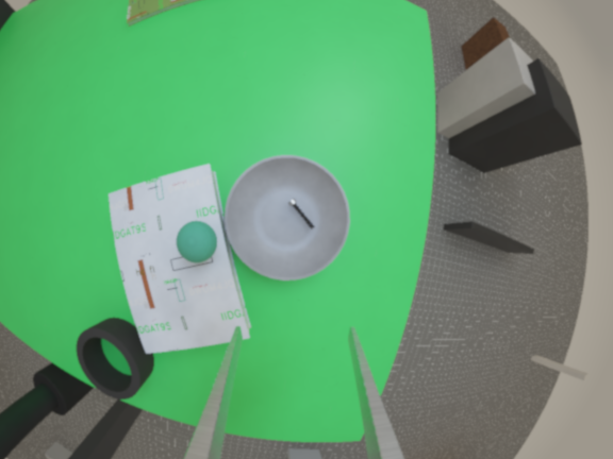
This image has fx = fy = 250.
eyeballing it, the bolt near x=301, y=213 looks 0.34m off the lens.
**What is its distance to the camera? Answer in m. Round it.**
0.28m

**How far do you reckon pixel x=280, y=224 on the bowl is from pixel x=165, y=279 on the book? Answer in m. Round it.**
0.14m

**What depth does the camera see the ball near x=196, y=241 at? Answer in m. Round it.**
0.2m

